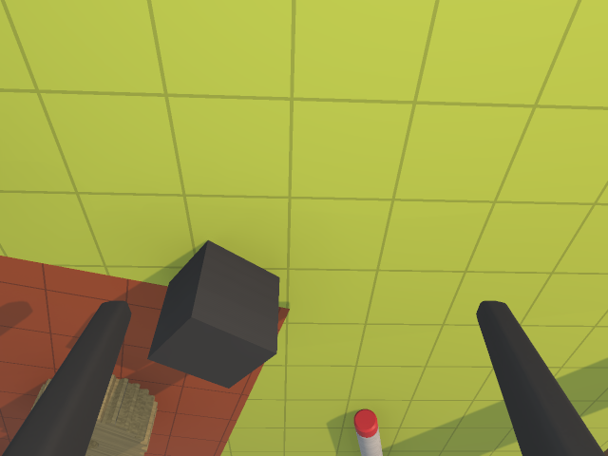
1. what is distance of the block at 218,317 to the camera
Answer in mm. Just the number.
131
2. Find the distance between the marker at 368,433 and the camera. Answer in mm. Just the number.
225
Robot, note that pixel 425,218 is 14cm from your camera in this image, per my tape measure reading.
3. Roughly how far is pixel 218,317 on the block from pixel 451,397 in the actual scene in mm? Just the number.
149
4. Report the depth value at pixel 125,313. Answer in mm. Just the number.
109
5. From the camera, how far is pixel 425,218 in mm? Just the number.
140
